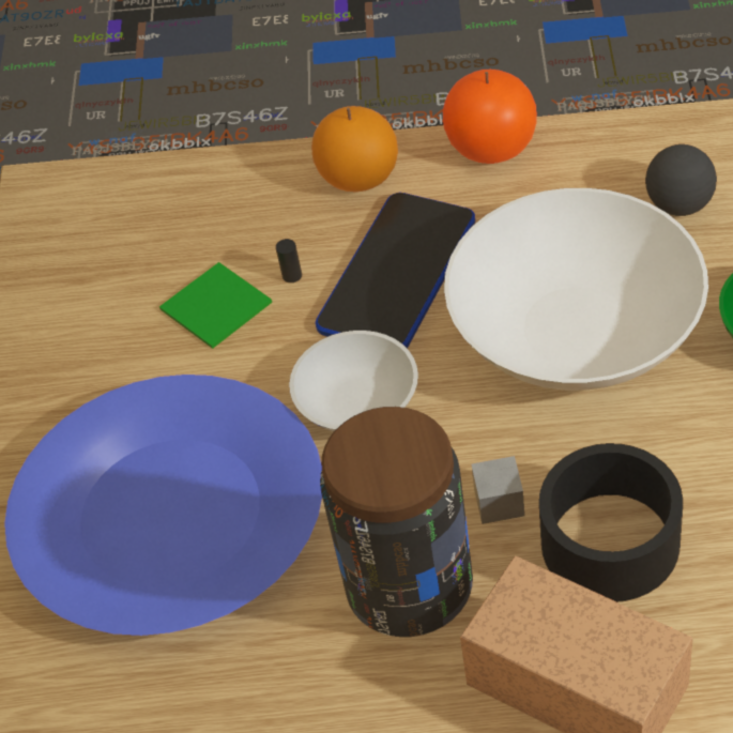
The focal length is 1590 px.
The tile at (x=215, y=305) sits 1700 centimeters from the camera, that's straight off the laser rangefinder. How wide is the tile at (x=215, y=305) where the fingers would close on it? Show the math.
1700 centimeters can't be right, so I'll go by the picture.
Distance from the camera ≈ 117.8 cm
Edges: (185, 327), (245, 281)
Apparent size = √((245 − 185)² + (327 − 281)²) = 76 px
Real size = distance from the camera × apparent size ÷ focal length = 117.8 × 76 ÷ 1590 = 5.6 cm
